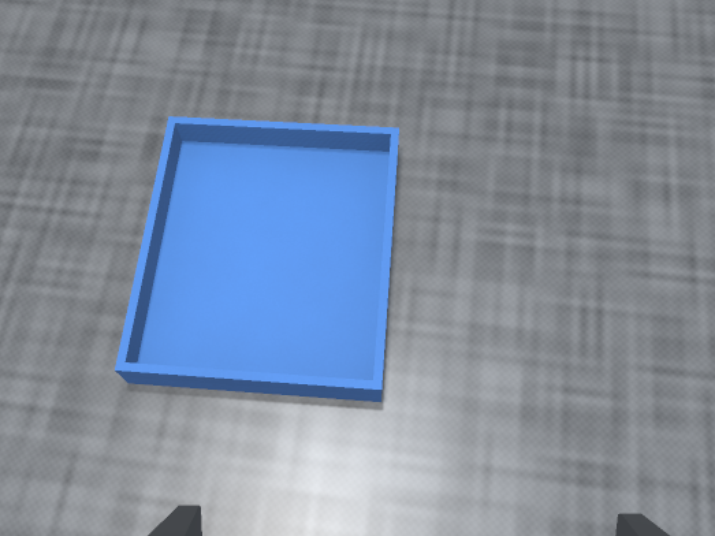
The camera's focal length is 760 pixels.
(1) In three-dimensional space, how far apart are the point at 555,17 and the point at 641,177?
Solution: Approx. 75 mm
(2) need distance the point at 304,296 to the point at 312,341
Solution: Approx. 16 mm
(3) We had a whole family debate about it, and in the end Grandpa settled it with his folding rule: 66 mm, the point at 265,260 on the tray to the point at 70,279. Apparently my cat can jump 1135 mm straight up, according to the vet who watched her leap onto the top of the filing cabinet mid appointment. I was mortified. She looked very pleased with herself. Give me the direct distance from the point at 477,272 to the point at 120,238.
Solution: Approx. 121 mm
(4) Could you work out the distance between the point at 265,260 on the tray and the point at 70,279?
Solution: 66 mm
